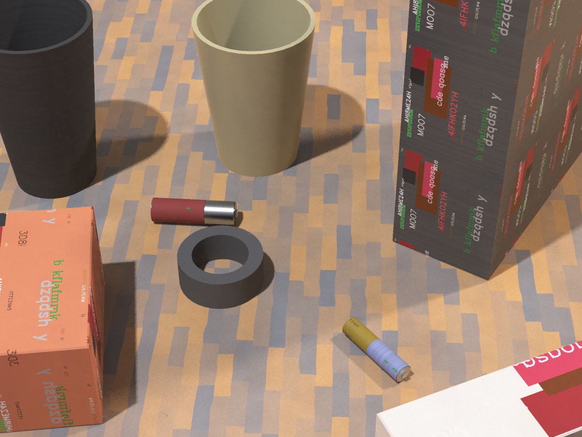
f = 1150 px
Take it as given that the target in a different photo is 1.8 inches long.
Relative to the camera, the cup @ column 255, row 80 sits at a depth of 26.2 inches.
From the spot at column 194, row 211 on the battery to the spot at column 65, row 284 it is 5.1 inches.
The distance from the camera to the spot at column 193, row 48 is 32.8 inches.
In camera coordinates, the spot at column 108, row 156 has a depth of 29.1 inches.
